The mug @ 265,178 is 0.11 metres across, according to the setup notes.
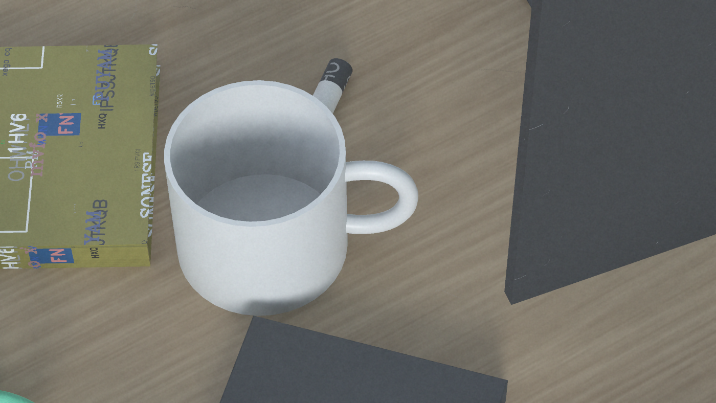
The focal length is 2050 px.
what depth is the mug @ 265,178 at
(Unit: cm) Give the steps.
True size ≈ 11.0 cm (your figure)
Endpoints: (180, 265), (339, 126)
Size in the image = √((339 − 180)² + (265 − 126)²) = 211 px
Depth = focal length × true size ÷ size in the image = 2050 × 11.0 ÷ 211 = 106.9 cm
